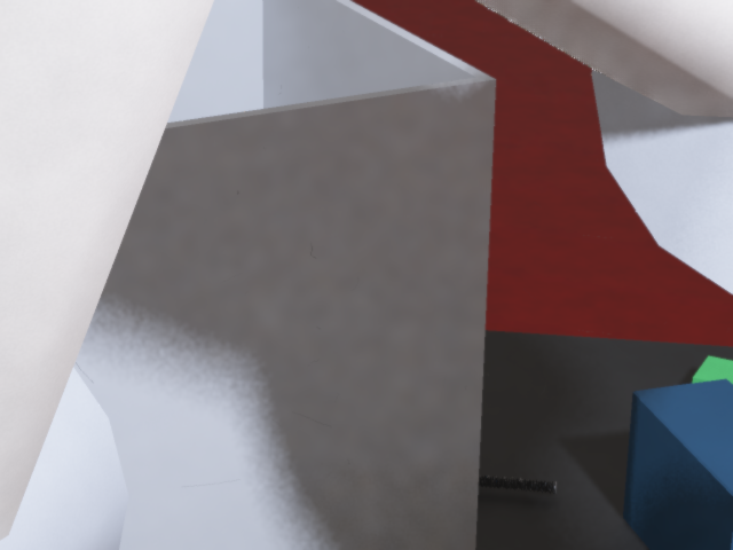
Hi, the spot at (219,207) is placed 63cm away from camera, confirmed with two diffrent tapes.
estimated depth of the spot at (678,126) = 45cm
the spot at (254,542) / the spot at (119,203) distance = 30cm
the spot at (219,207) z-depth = 63cm
